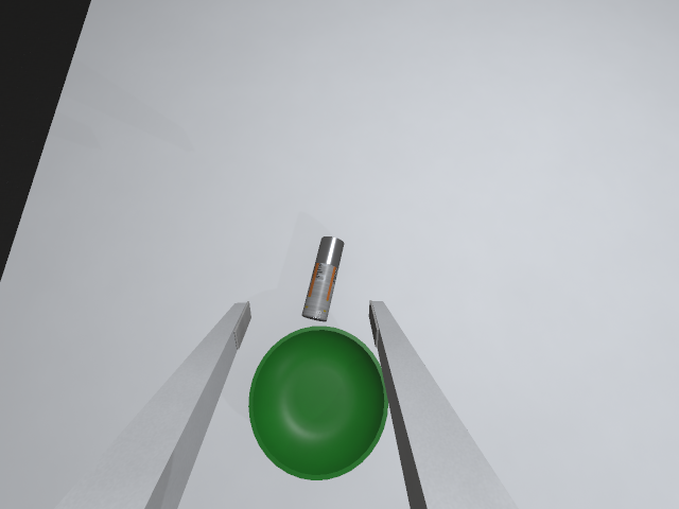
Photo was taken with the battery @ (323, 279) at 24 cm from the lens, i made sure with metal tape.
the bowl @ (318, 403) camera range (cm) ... 23
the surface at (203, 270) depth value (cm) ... 26
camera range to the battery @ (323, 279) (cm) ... 24
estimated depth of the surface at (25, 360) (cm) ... 24
